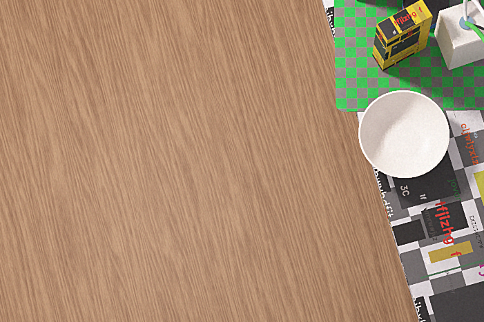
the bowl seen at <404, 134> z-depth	3.31 metres.
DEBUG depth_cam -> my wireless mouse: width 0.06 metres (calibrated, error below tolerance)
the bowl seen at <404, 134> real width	0.16 metres.
